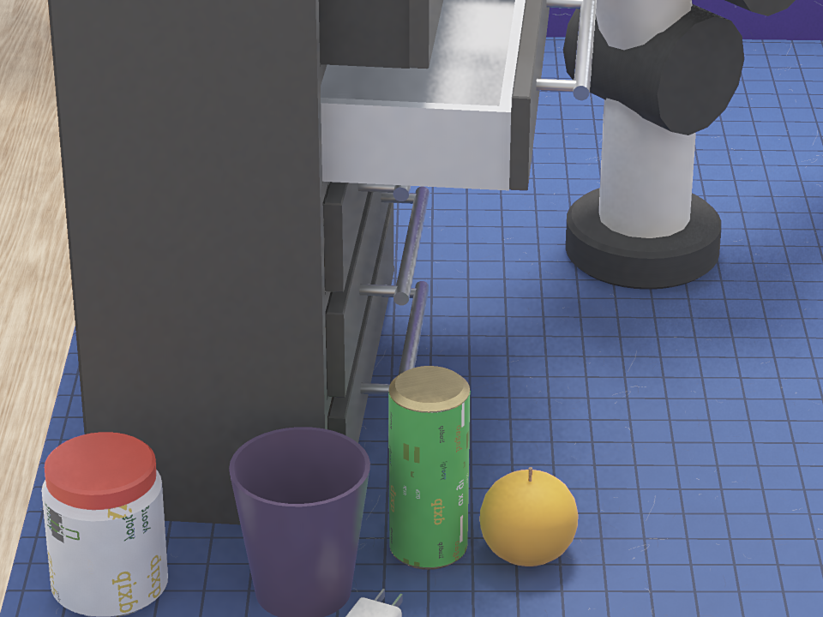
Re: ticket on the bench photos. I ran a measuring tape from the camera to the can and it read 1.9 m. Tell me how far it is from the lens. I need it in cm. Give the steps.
Depth = 190.0 cm (from the question)
No estimate is needed, so the answer is 190.0 cm.
